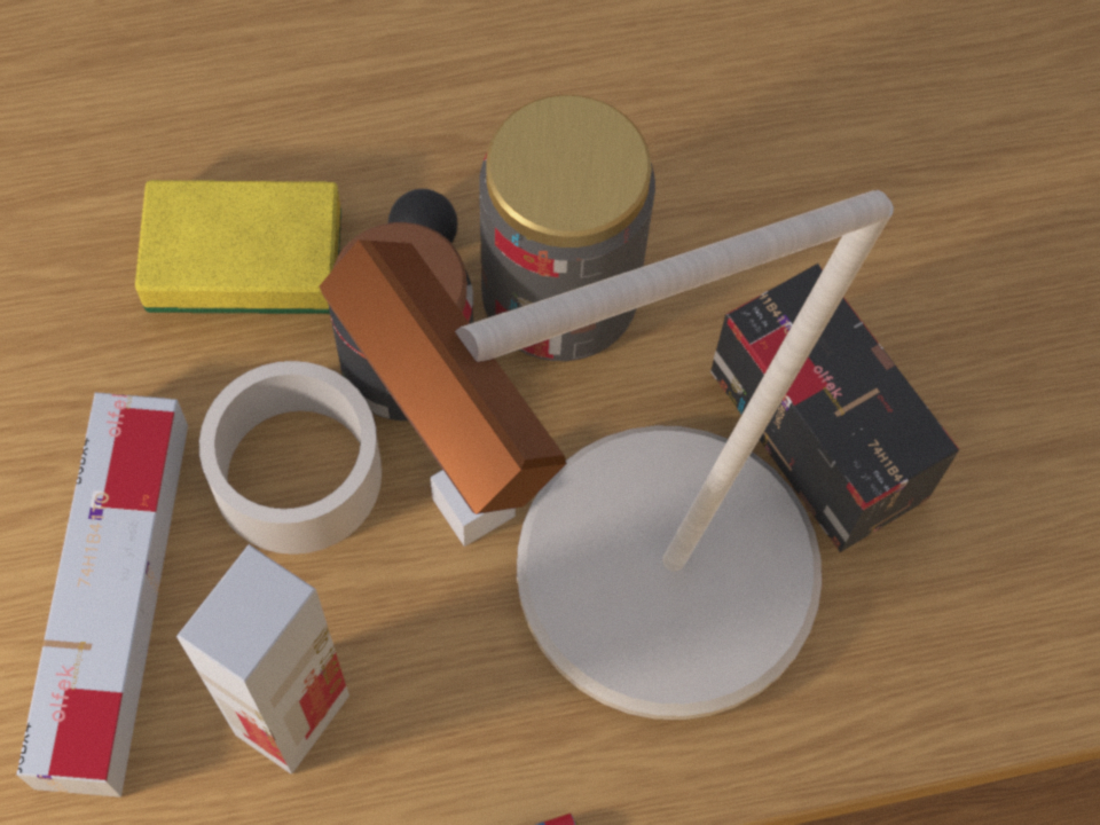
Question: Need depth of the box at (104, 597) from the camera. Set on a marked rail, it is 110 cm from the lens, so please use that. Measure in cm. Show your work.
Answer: Depth = 110.0 cm (as stated)
No estimate is needed, so the answer is 110.0 cm.
